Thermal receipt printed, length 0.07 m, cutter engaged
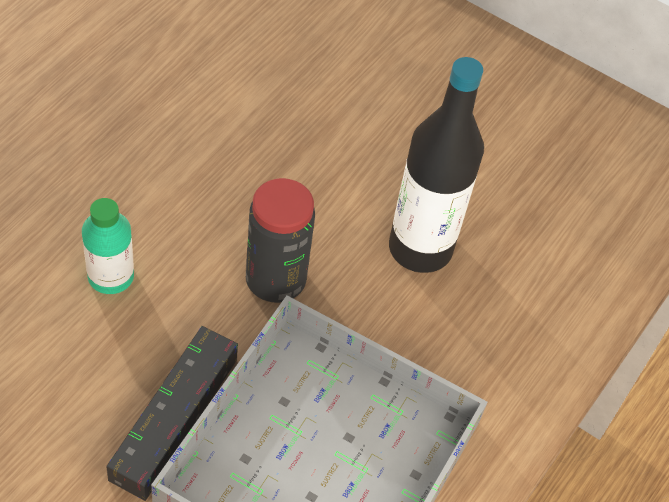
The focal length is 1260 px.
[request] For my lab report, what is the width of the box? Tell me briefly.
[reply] The span of the box from edge to edge is 0.05 m.
